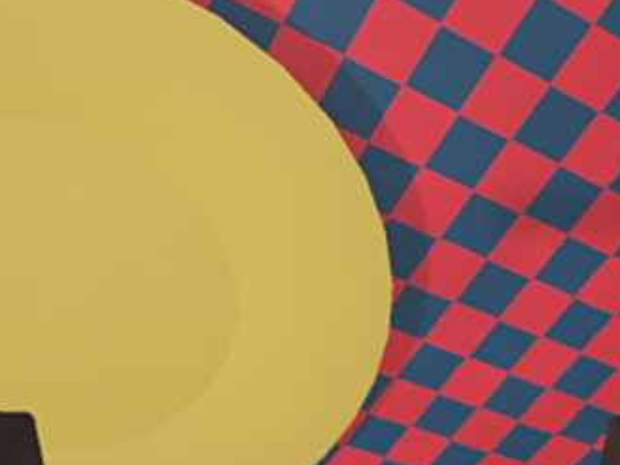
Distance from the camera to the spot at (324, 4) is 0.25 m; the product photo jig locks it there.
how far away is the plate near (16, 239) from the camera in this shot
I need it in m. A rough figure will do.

0.29 m

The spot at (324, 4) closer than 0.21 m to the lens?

No

